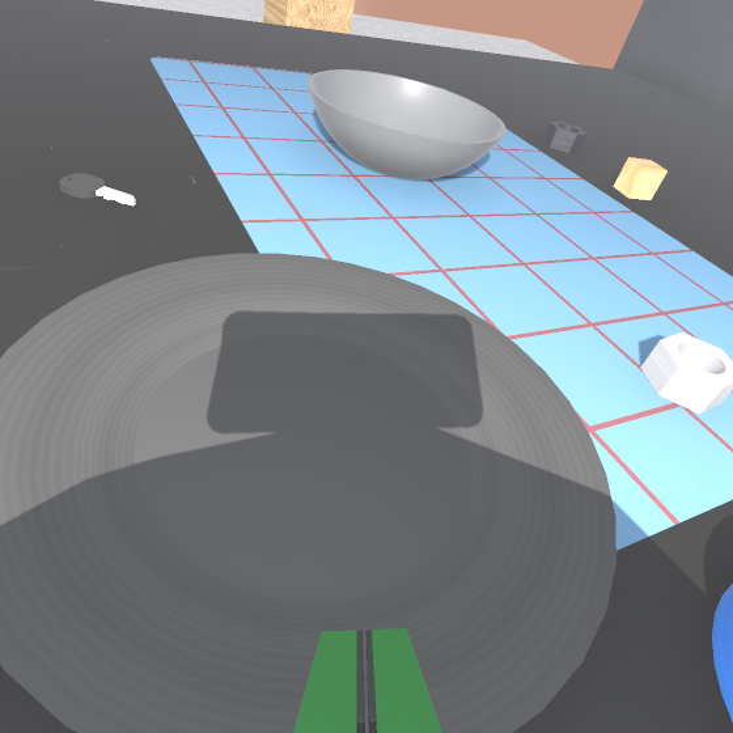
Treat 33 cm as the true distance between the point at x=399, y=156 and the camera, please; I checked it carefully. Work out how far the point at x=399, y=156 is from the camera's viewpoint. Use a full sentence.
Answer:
The range from the camera to the point at x=399, y=156 is 33 cm.
